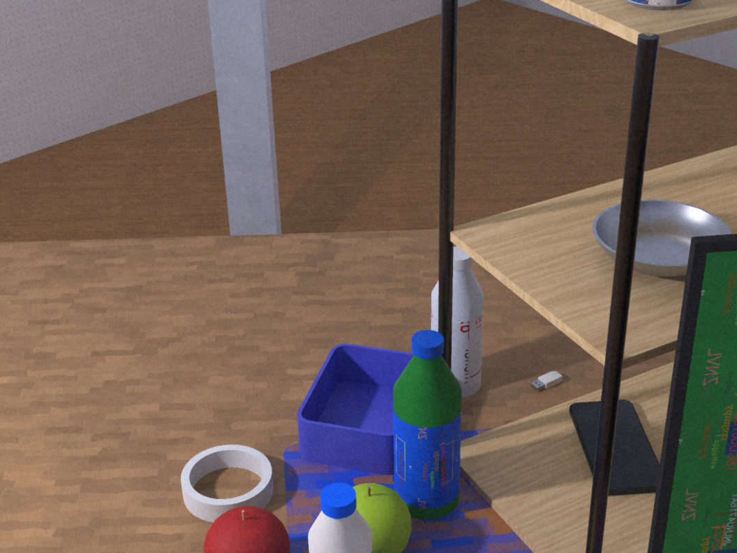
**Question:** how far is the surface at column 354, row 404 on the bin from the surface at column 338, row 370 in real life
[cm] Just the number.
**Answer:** 4.8

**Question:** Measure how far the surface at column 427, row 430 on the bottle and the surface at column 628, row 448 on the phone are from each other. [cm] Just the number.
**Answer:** 24.9

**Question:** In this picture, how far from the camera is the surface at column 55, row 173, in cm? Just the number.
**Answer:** 326.6

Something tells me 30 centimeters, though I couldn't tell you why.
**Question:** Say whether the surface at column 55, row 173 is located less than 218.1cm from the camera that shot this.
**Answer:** No.

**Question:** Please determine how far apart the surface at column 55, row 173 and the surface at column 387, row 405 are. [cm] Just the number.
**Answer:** 218.7

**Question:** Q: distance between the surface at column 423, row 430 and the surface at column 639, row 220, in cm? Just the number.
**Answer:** 28.2

